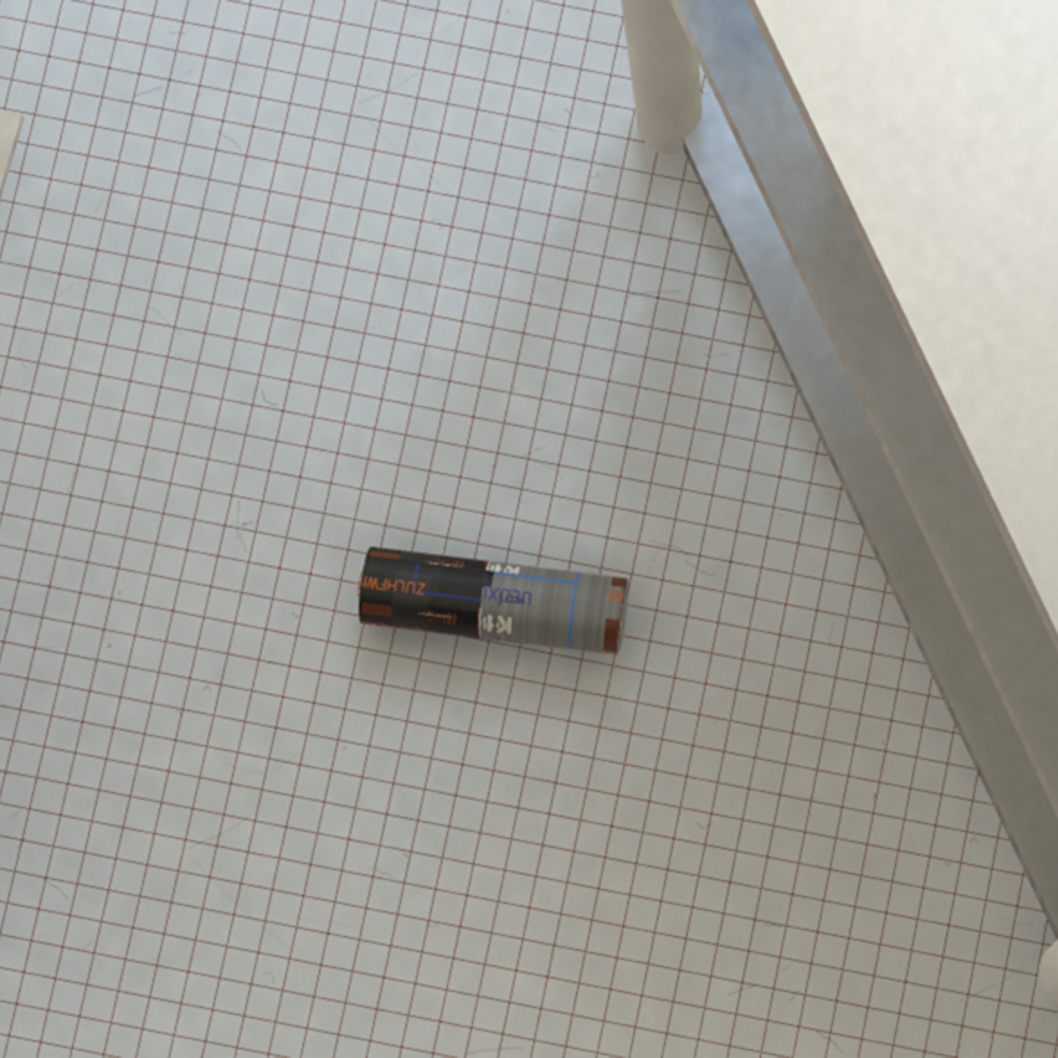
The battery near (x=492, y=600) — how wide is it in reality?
Roughly 0.02 m.
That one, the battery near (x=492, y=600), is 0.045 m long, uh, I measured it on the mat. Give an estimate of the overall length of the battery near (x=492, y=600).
0.045 m.
